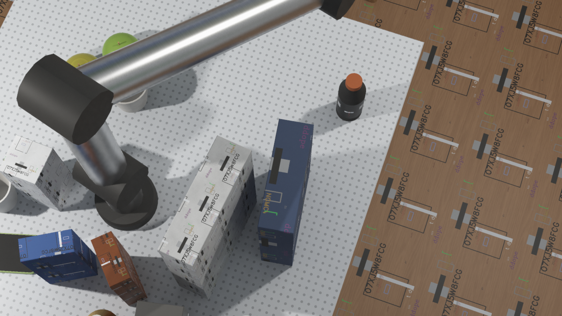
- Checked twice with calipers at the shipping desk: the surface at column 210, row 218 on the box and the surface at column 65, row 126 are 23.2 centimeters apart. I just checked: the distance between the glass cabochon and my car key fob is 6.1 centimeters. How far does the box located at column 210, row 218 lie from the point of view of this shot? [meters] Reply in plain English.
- Measured from the camera, the box located at column 210, row 218 is 1.08 meters away.
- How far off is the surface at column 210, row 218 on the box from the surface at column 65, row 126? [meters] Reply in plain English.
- The segment joining the surface at column 210, row 218 on the box and the surface at column 65, row 126 has a length of 0.232 meters.
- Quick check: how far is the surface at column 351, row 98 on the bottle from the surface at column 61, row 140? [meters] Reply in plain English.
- Measured in 3D, the distance from the surface at column 351, row 98 on the bottle to the surface at column 61, row 140 is 0.439 meters.
